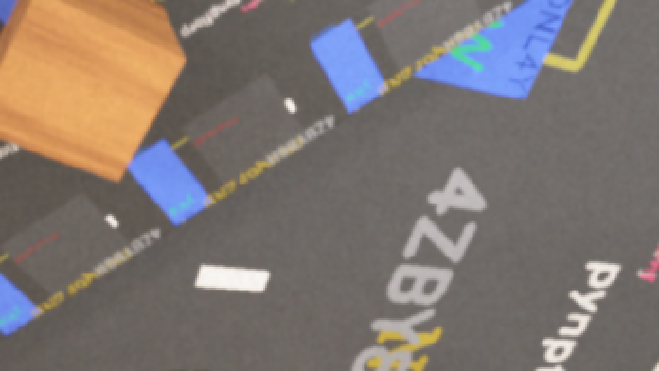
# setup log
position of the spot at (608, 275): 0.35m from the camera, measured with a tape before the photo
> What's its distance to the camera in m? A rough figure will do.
0.35m
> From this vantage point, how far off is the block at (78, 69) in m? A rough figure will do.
Around 0.14m
